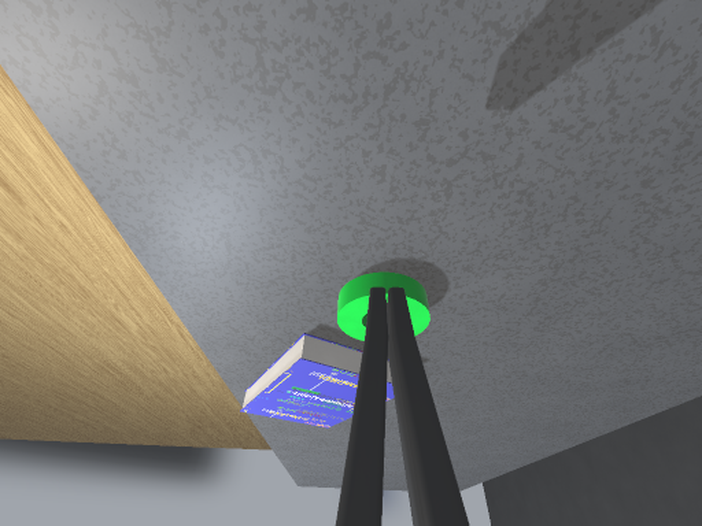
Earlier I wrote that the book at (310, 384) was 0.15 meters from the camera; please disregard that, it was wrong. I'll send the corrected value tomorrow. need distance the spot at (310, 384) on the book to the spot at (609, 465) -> 0.695 meters
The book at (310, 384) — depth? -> 0.314 meters
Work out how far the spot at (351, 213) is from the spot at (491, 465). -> 0.81 meters
